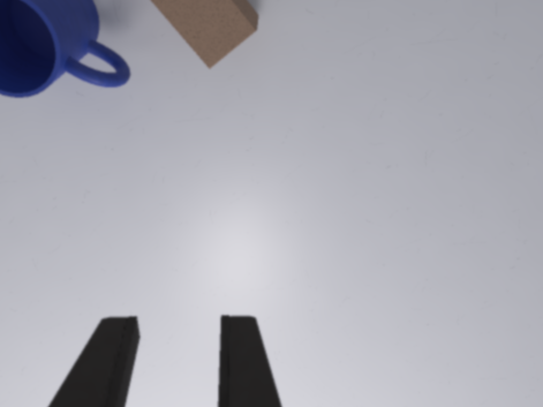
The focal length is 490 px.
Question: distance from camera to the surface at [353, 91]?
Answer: 0.374m

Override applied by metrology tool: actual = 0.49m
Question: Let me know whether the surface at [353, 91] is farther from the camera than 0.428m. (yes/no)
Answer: yes

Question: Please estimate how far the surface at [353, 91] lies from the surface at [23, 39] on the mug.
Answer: 0.327m

